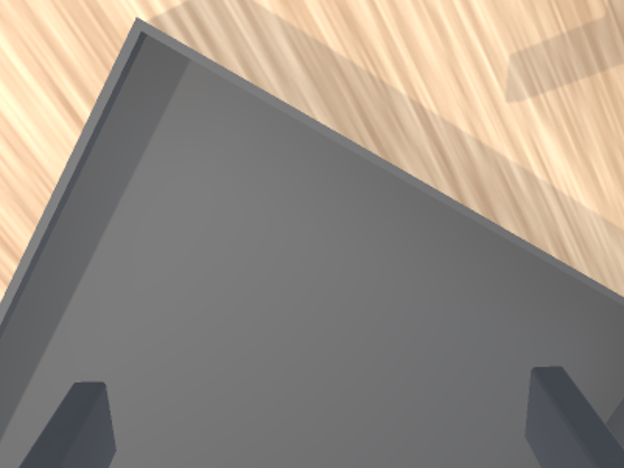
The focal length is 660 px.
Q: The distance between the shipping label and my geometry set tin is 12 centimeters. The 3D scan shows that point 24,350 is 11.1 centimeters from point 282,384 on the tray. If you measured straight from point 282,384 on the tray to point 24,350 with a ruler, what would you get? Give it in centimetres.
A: 11.1 centimeters
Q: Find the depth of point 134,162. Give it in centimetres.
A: roughly 26.2 centimeters
